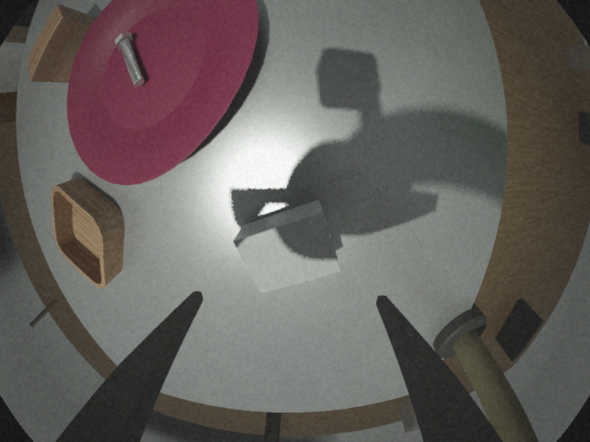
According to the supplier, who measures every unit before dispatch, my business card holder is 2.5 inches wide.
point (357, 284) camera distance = 7.2 inches
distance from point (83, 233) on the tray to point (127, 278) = 3.3 inches
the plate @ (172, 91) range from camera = 4.8 inches
